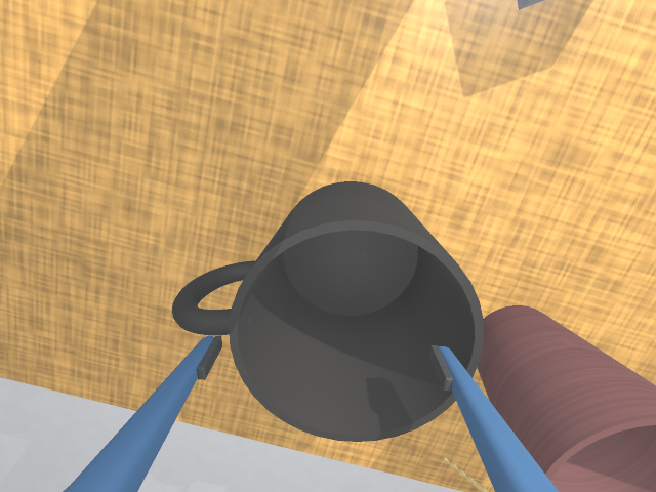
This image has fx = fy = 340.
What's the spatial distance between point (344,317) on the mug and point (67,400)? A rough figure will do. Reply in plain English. Estimated: 169 cm.
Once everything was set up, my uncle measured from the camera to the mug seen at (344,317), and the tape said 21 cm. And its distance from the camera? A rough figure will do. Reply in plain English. Depth: 21 cm.
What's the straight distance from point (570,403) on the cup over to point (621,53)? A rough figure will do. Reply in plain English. 17 cm
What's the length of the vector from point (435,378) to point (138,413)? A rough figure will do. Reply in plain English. It comes to 10 cm.
